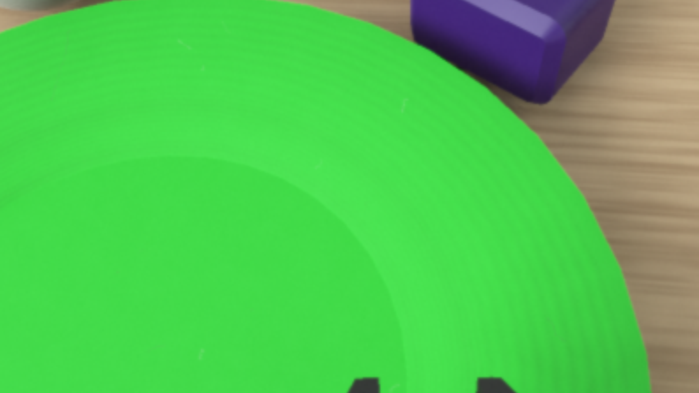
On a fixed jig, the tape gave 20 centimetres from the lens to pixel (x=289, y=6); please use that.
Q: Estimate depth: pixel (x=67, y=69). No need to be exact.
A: Pixel (x=67, y=69) has a depth from the camera of 20 centimetres.
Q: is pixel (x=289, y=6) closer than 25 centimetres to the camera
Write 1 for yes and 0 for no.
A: 1
